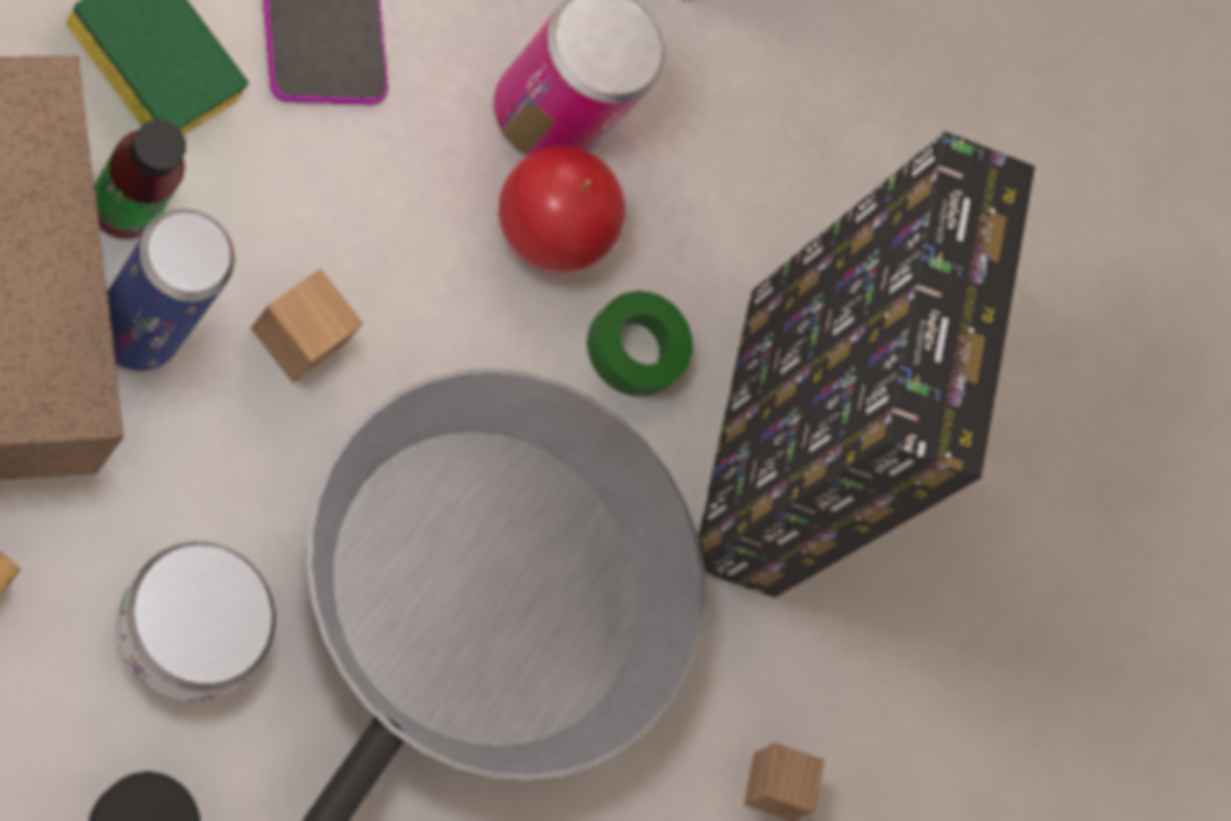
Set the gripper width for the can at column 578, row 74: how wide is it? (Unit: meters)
Around 0.07m.
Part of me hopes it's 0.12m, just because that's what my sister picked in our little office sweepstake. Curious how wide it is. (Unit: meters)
Around 0.07m.
